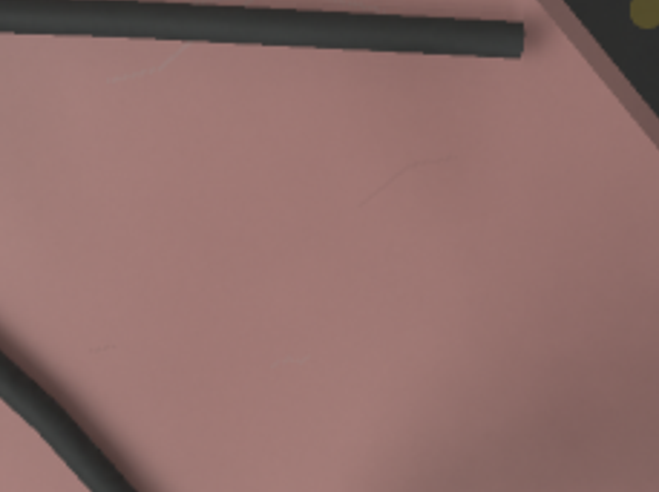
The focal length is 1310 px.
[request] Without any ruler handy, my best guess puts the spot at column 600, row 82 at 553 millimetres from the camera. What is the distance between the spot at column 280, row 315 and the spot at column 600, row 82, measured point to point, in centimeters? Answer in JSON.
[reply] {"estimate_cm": 3.9}
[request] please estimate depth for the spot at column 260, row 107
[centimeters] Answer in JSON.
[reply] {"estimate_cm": 12.6}
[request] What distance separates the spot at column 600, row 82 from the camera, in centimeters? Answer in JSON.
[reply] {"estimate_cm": 12.5}
